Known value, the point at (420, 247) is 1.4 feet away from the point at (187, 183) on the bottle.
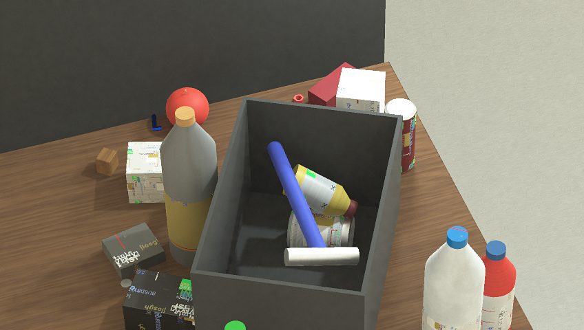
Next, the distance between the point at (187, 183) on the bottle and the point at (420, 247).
1.4 feet
